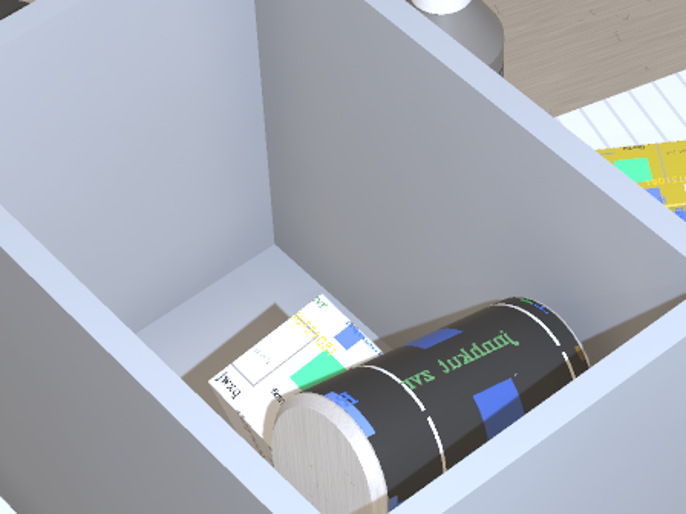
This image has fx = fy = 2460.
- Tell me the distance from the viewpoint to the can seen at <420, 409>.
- 36.7 inches.
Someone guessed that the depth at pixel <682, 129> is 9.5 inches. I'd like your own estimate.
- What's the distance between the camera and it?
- 49.4 inches.
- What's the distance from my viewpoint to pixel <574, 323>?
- 39.6 inches.
